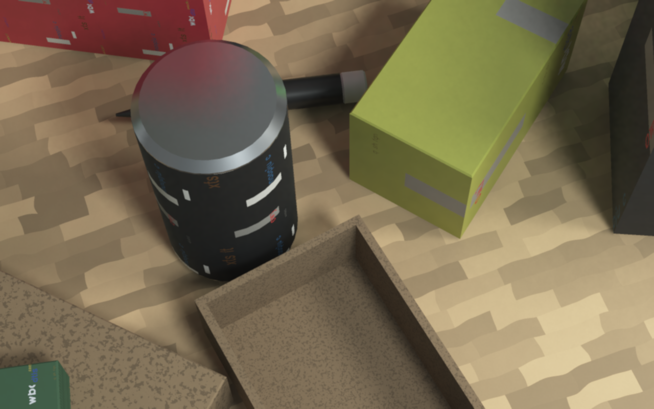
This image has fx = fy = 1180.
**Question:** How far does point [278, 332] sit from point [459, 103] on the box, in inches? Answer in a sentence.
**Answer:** The vector from point [459, 103] on the box to point [278, 332] has a length of 5.5 inches.

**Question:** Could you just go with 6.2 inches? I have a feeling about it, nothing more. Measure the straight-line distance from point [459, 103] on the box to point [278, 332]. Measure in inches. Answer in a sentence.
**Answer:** Point [459, 103] on the box and point [278, 332] are 5.5 inches apart.

